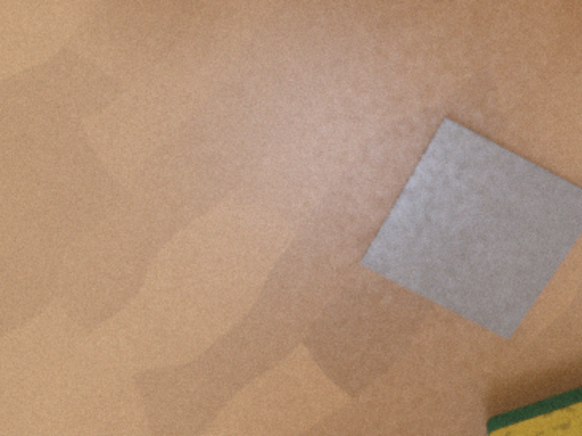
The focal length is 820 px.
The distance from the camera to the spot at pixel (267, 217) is 22.7 centimeters.
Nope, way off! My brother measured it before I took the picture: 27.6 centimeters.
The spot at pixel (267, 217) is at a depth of 27.6 centimeters.
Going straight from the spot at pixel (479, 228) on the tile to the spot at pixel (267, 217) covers 7 centimeters.
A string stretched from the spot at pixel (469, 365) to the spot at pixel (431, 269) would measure 4 centimeters.
